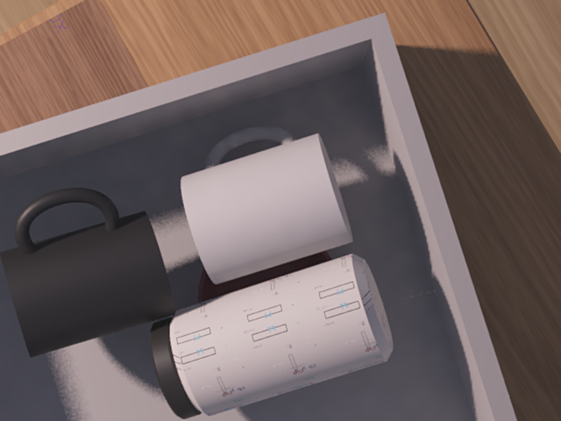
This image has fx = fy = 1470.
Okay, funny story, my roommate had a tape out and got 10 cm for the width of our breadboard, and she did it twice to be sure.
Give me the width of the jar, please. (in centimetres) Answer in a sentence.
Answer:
For the jar, the width is 7 cm.
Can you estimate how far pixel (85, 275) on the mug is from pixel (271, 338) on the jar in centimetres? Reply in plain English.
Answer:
Straight-line distance, pixel (271, 338) on the jar to pixel (85, 275) on the mug: 13 cm.
